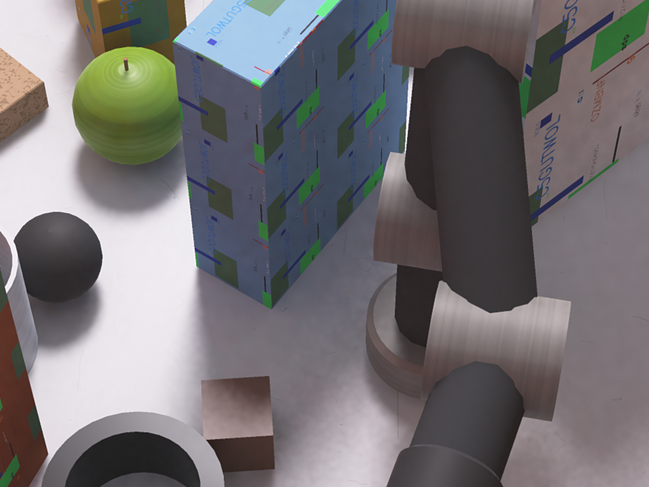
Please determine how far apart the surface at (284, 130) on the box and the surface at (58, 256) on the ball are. about 175 mm
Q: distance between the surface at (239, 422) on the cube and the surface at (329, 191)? about 166 mm
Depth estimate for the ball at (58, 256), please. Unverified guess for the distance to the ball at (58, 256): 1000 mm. about 1089 mm
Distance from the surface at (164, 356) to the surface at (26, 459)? about 116 mm
